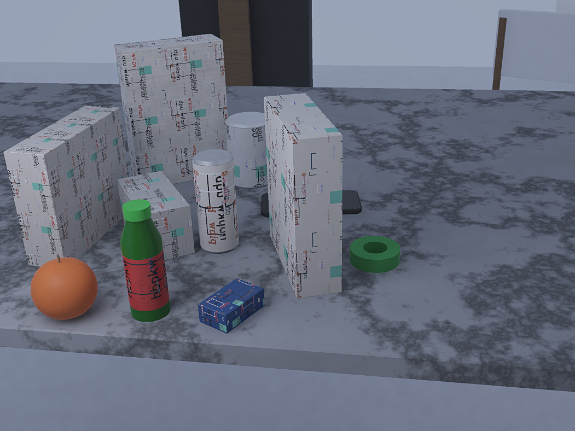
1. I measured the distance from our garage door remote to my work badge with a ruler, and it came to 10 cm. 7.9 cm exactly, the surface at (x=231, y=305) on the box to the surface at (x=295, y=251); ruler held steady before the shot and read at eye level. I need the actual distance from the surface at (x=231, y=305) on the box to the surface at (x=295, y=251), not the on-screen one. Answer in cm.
7.9 cm
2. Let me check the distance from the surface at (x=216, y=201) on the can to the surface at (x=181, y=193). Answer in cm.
approximately 19.4 cm
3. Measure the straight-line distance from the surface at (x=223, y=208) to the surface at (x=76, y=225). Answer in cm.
approximately 16.3 cm
